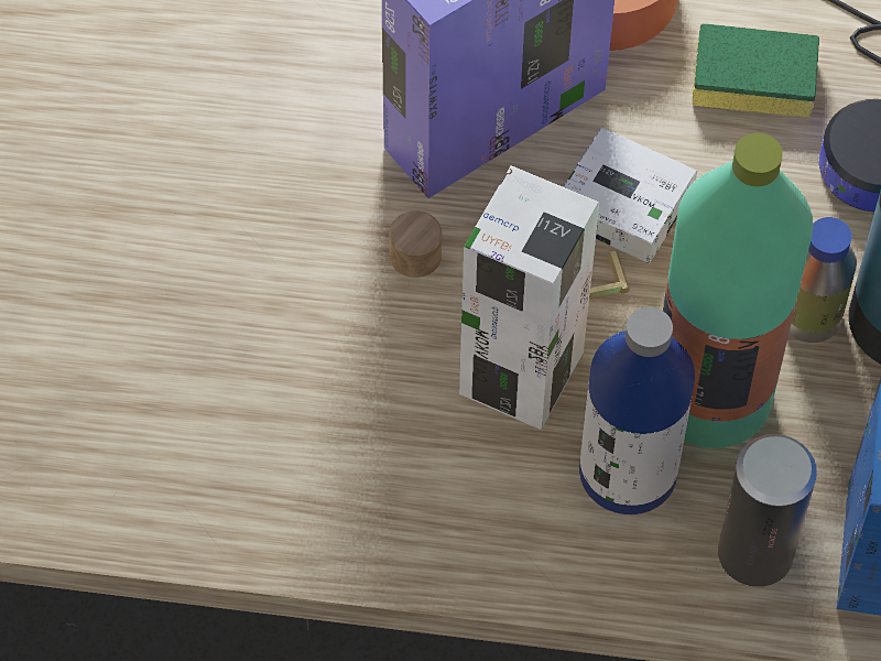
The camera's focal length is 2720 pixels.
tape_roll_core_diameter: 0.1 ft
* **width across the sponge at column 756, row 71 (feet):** 0.2
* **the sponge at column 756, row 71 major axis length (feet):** 0.3
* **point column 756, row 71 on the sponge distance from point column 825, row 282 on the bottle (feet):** 0.8
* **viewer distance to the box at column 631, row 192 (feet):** 6.6
